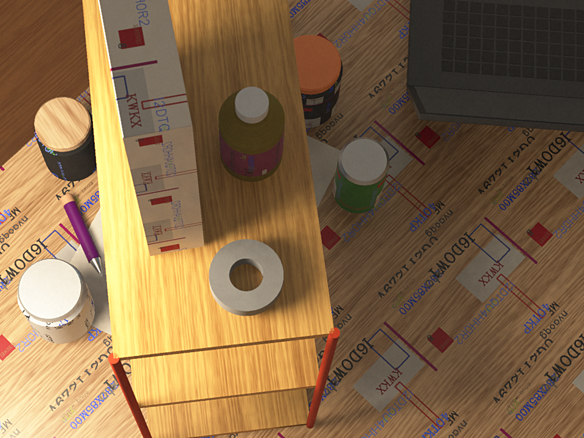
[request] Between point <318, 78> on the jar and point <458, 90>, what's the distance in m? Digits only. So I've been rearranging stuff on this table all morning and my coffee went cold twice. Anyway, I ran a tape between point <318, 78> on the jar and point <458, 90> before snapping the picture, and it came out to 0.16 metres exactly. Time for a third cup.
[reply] 0.16
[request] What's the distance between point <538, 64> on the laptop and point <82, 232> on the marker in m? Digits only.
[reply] 0.49
